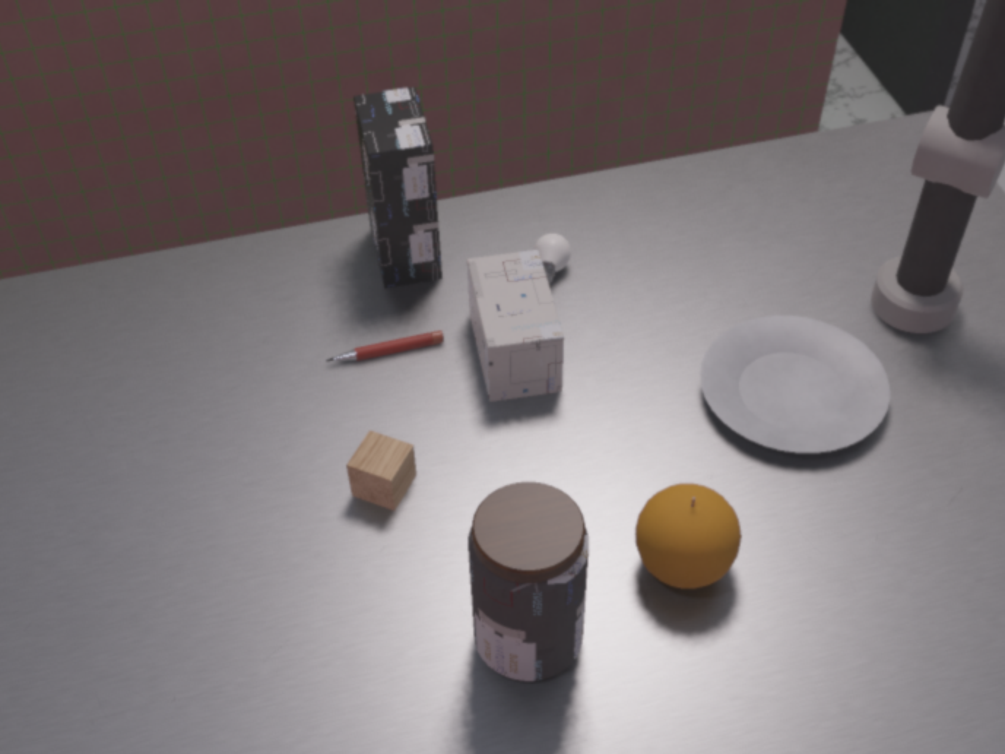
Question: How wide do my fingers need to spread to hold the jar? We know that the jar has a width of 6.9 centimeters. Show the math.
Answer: True span = 6.9 cm (from the question)
So the width is 6.9 cm.
